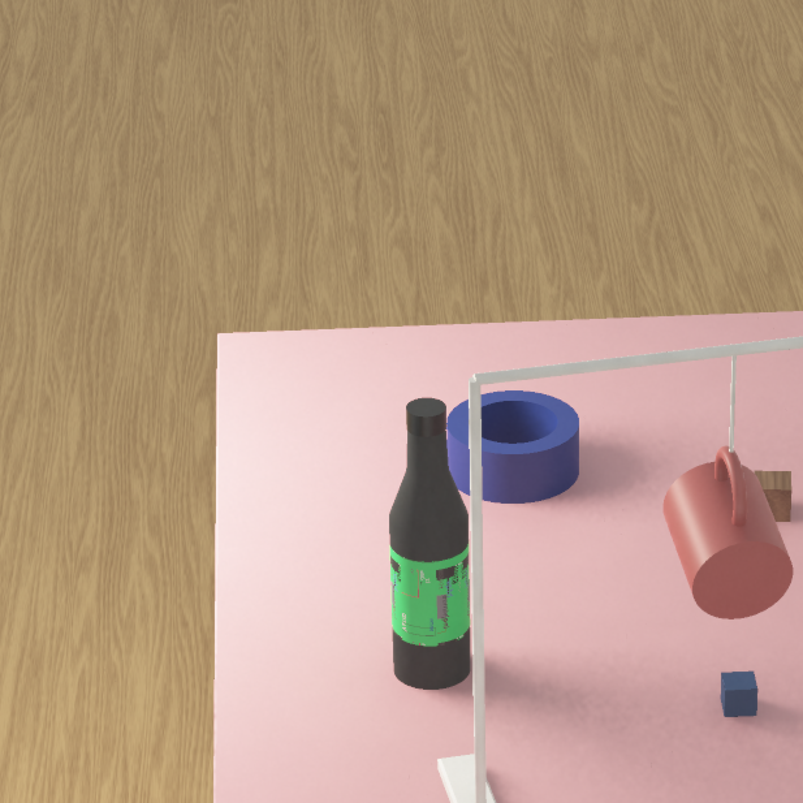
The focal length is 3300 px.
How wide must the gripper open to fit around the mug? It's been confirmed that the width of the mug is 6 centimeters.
6 centimeters
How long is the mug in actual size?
Approximately 10 centimeters
